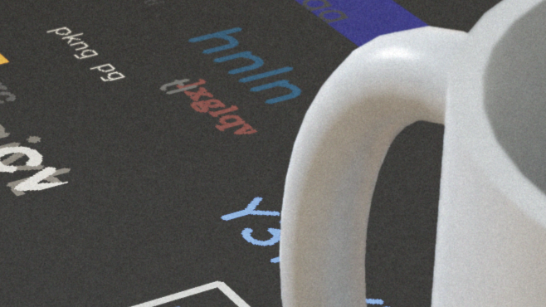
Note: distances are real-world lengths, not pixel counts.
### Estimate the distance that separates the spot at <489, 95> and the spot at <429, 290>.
131 mm

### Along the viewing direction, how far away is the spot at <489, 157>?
220 mm

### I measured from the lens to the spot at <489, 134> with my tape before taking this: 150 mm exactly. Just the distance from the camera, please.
150 mm

